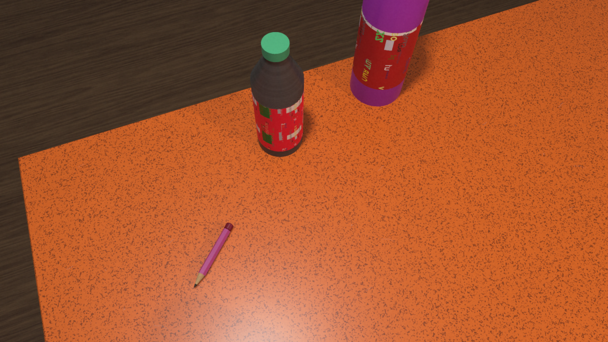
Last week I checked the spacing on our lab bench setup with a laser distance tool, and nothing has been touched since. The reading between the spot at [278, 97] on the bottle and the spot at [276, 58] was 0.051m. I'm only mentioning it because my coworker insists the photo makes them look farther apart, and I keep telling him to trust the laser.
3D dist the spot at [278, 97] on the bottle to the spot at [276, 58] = 0.051m
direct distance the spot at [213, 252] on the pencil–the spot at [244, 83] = 1.114m
